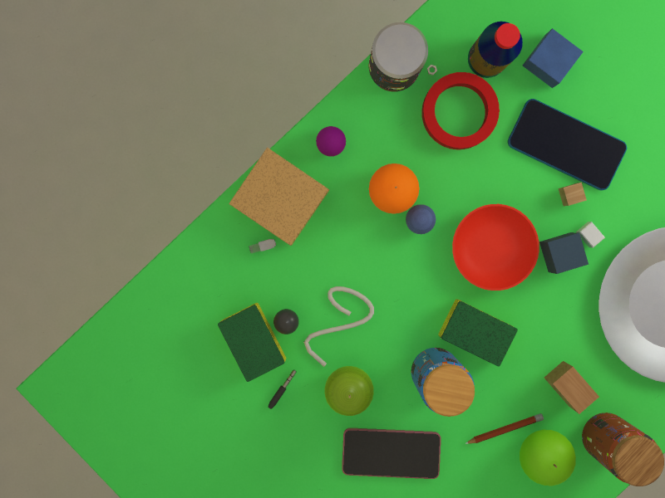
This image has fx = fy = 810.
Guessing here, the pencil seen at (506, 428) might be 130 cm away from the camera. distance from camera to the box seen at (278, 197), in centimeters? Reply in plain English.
Its depth is about 113.4 cm.
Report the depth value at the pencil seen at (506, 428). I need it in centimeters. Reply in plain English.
Looks like 117.3 cm.
